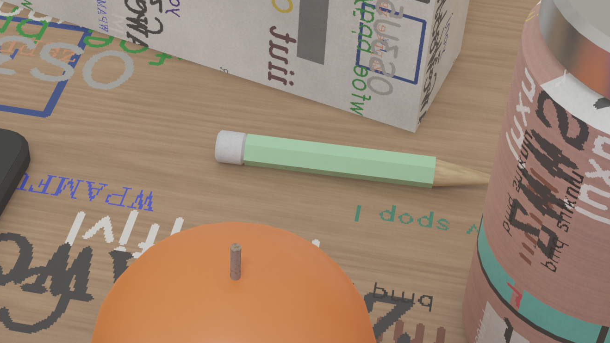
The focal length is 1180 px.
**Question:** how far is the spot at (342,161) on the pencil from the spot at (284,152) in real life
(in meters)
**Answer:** Close to 0.019 metres.

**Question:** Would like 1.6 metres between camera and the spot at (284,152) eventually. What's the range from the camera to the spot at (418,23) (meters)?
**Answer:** I'd say 0.384 metres.

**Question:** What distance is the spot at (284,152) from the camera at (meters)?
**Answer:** I'd estimate 0.392 metres.

